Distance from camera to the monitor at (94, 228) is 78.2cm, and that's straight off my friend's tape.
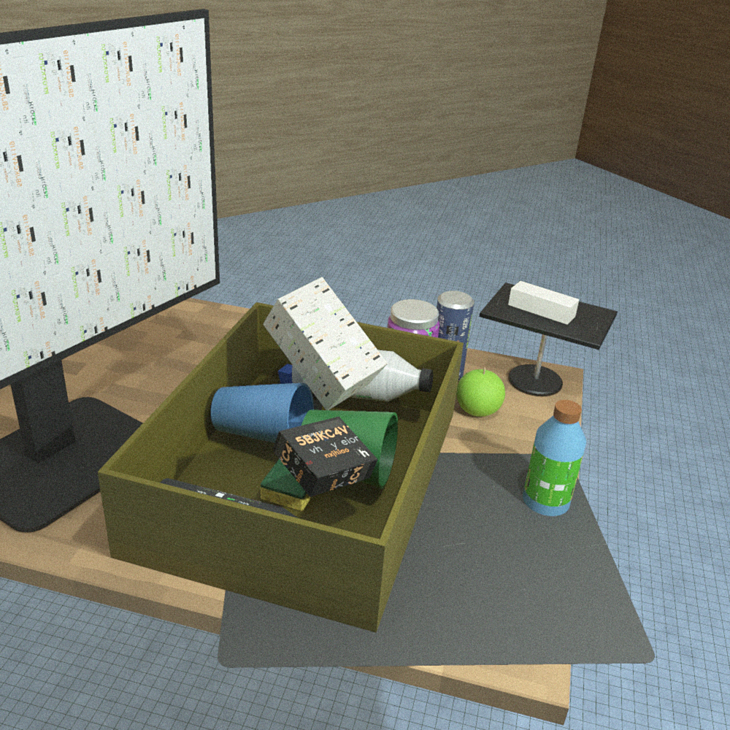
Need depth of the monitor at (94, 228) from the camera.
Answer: I'll go with the given 78.2cm.
